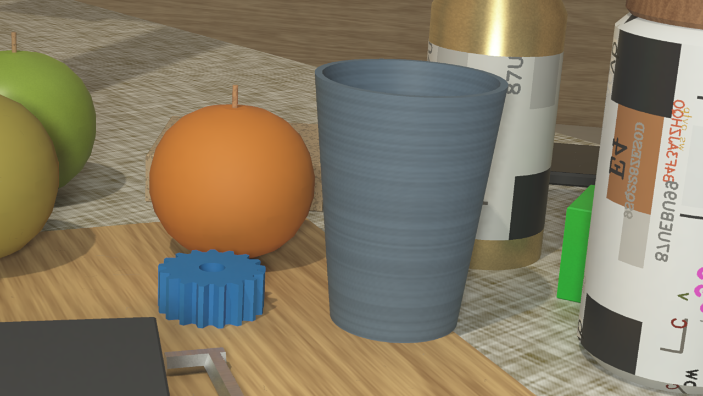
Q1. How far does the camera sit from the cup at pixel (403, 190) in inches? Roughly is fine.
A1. roughly 17 inches

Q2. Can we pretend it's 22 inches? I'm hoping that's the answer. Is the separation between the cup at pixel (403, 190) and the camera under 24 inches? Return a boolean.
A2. true

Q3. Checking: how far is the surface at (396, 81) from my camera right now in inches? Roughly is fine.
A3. roughly 19 inches

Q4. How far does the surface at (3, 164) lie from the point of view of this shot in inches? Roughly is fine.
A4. roughly 19 inches

